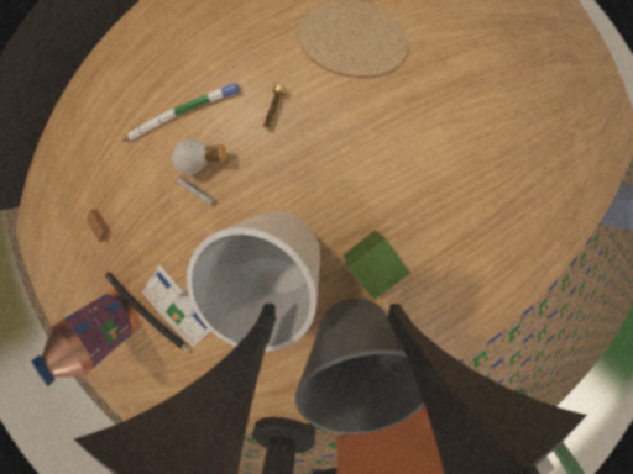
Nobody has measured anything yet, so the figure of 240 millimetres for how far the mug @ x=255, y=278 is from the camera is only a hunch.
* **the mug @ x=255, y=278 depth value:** 186 millimetres
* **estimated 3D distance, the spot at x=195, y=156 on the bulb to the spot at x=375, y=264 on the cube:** 153 millimetres
